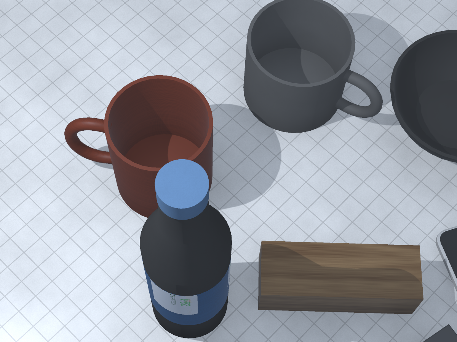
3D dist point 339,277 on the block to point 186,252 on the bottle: 17 centimeters
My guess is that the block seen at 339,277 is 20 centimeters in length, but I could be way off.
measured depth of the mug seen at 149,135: 75 centimeters
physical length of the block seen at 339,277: 12 centimeters
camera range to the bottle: 53 centimeters
